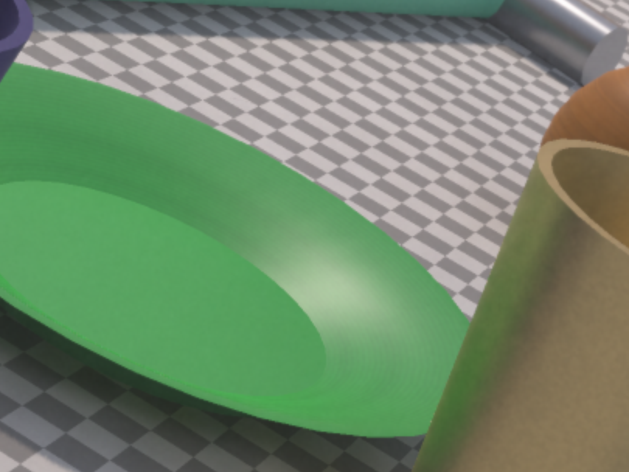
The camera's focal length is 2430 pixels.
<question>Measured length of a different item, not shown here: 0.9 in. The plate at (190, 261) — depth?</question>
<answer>23.5 in.</answer>
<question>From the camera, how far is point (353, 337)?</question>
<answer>23.3 in.</answer>
